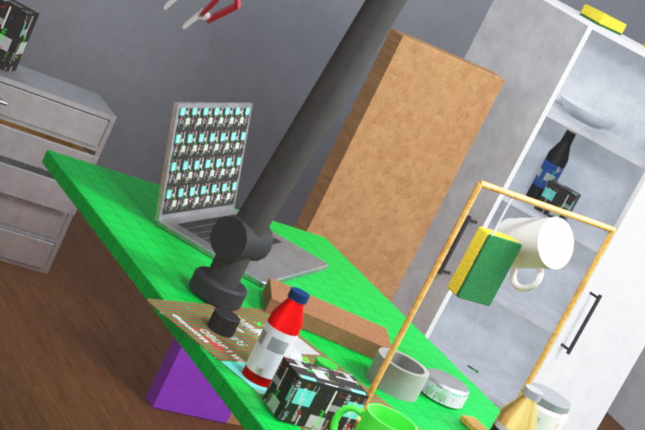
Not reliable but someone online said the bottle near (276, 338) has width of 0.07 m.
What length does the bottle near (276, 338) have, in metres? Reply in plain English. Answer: Somewhere around 0.16 m.
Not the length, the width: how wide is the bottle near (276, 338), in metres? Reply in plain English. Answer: I'd estimate 0.05 m.
